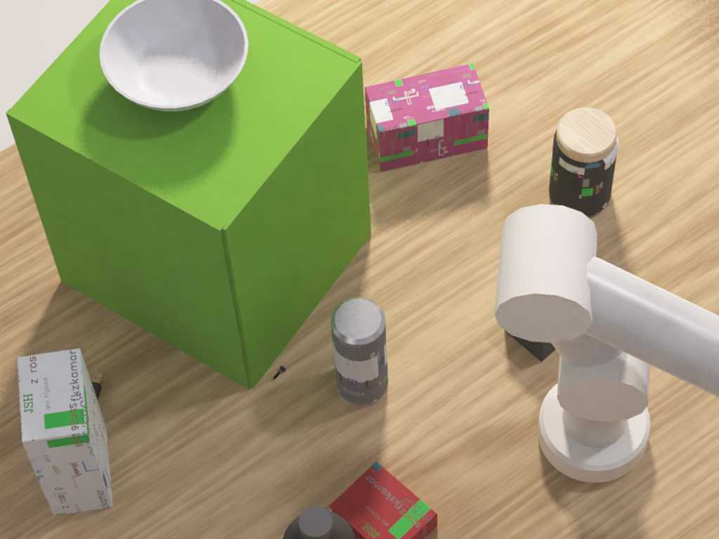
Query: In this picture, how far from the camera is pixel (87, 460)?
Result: 1.75 meters
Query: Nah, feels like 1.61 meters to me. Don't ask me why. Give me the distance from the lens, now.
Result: 1.75 meters
